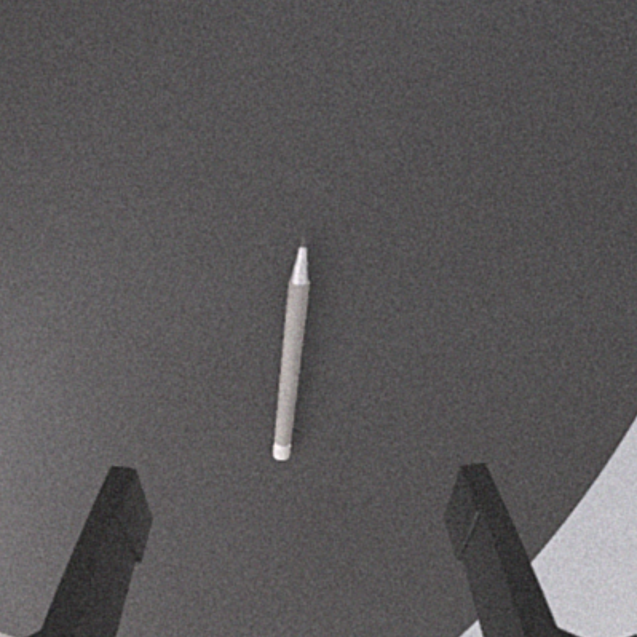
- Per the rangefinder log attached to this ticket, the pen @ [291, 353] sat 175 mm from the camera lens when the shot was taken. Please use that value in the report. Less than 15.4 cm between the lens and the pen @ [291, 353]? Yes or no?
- no
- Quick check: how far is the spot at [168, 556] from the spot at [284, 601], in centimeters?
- about 9.5 cm
